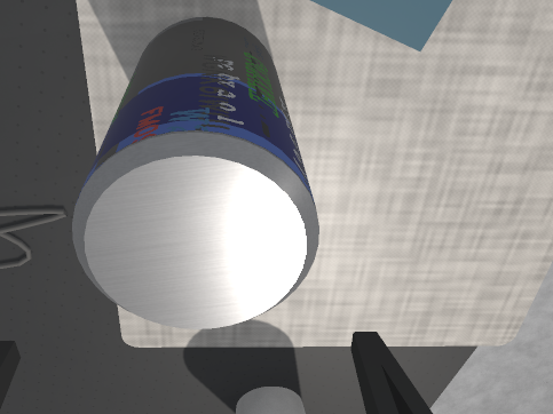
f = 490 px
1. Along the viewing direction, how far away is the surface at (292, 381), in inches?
14.2
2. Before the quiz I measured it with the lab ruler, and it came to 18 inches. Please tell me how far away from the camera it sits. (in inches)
18
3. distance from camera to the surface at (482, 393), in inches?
85.5
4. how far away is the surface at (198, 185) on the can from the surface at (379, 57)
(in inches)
7.3
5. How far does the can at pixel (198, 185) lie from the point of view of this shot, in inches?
5.9
